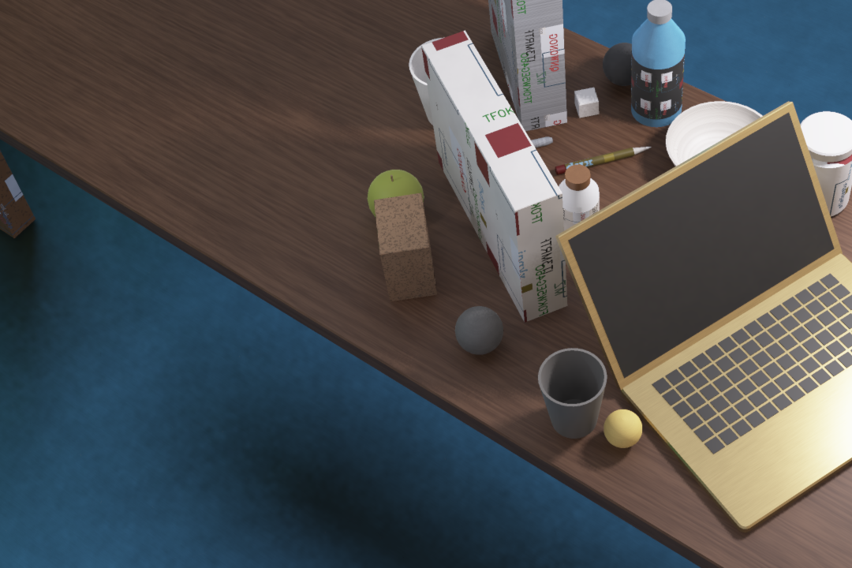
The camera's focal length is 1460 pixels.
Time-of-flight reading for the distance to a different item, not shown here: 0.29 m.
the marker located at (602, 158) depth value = 1.87 m.
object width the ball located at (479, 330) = 0.05 m.
